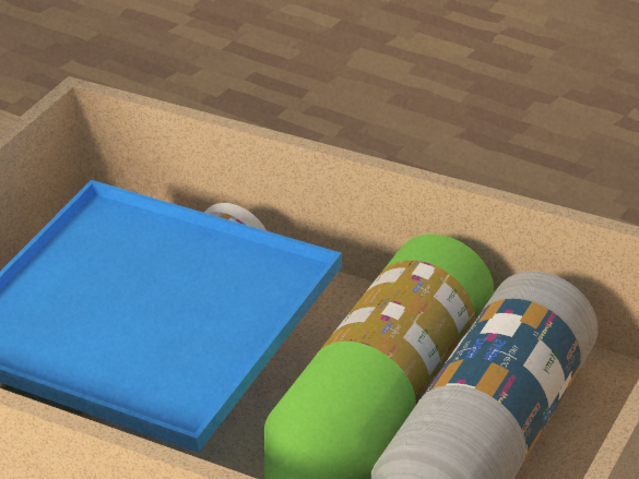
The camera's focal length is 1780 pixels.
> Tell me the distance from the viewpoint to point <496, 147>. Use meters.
3.36 m
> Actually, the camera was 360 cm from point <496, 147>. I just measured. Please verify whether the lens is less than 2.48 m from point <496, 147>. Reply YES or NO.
NO
